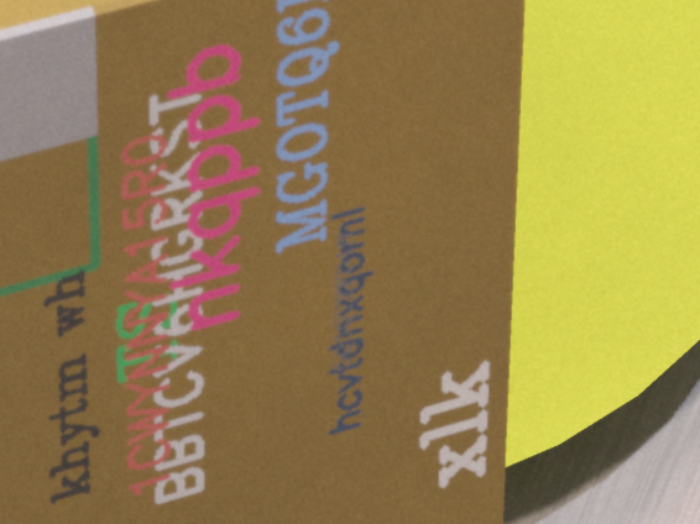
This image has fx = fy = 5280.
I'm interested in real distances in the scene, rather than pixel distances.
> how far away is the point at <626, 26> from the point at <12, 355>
The distance is about 316 mm.
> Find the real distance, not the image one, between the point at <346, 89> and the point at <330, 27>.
I'd say 10 mm.
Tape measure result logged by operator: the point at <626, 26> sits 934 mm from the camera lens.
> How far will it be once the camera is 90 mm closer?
Going by the figure you gave, it's 844 mm.
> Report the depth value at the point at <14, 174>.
618 mm.
